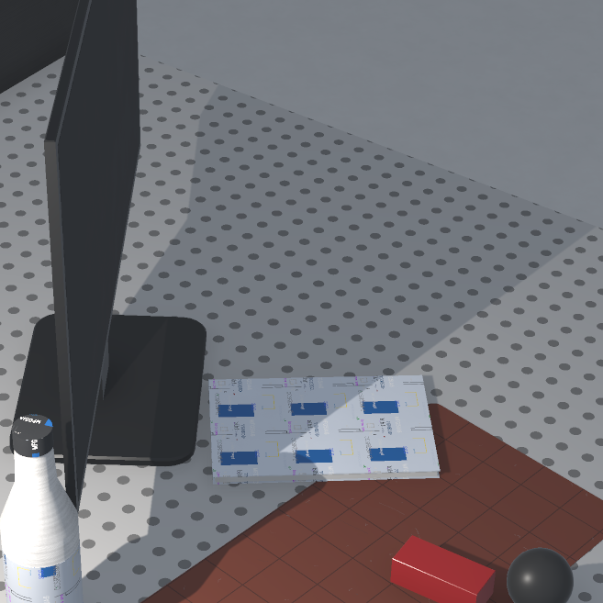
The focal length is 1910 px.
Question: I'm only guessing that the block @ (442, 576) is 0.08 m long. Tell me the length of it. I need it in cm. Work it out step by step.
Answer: Distance ≈ 162.4 cm
Edges: (395, 555), (489, 596)
Span in pixels = √((489 - 395)² + (596 - 555)²) = 103 px
Physical span = distance × span in pixels / focal length = 162.4 × 103 / 1910 = 8.8 cm
